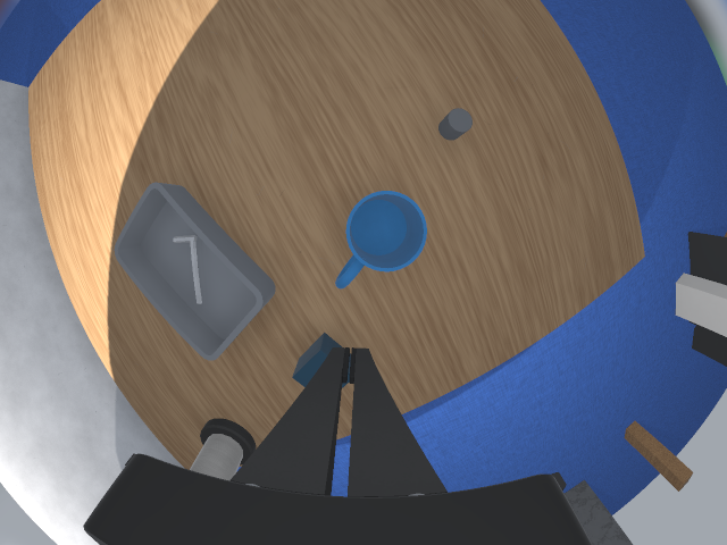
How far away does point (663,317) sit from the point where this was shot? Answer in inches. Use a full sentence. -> Point (663,317) is at a depth of 43.7 in.
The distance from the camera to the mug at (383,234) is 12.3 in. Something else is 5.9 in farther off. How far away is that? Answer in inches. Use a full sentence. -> That comes to 18.2 in.
